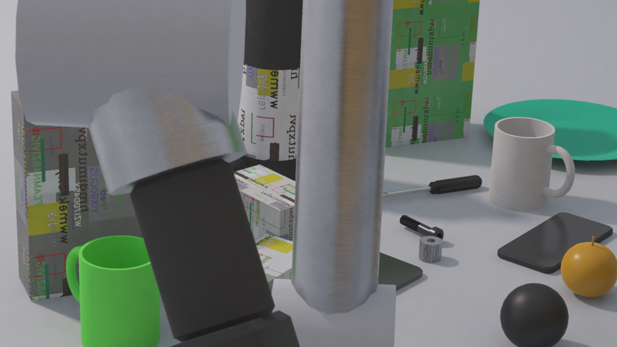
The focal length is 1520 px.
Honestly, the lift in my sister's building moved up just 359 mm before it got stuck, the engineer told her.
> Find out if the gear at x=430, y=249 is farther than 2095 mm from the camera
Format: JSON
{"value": false}
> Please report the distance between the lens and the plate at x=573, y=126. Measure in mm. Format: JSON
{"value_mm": 2076}
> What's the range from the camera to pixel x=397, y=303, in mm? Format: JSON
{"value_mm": 1578}
